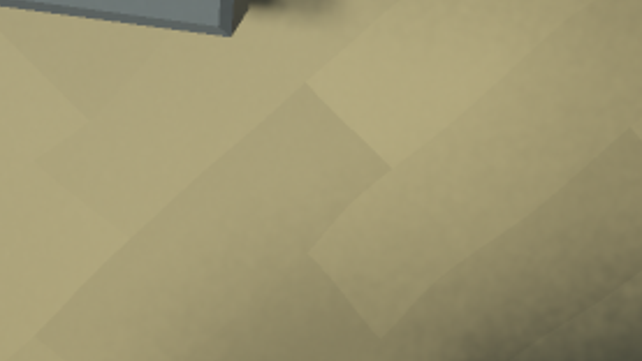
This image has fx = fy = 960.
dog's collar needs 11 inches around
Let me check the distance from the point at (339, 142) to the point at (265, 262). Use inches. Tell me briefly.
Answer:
Between the point at (339, 142) and the point at (265, 262), the distance is 0.9 inches.
